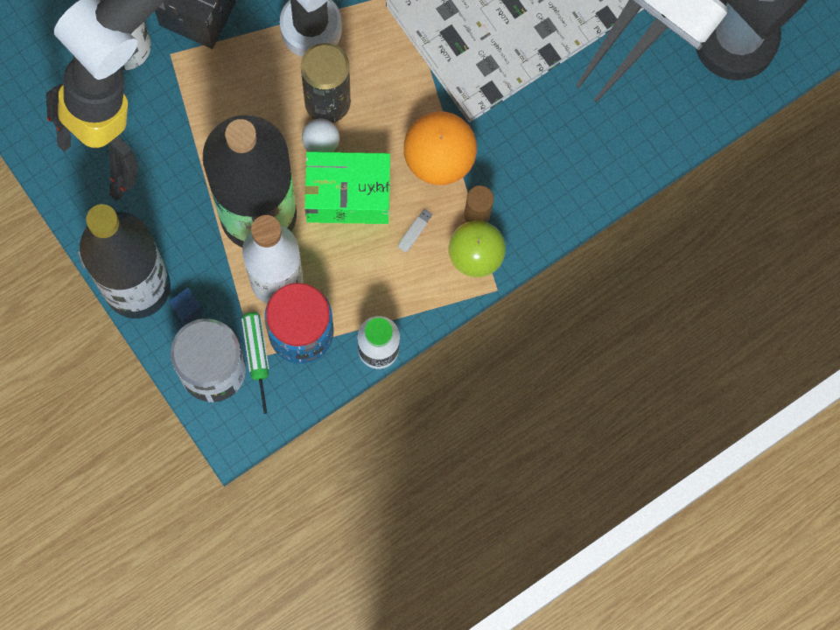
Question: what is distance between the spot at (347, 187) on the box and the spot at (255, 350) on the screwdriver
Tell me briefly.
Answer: Looks like 0.2 m.

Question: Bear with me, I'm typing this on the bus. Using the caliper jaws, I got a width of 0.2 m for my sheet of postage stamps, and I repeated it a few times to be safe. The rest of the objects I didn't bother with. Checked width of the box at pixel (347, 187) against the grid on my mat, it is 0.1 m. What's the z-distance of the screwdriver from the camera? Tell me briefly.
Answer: The depth is 2.4 m.

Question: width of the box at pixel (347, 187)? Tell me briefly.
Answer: 0.1 m wide.

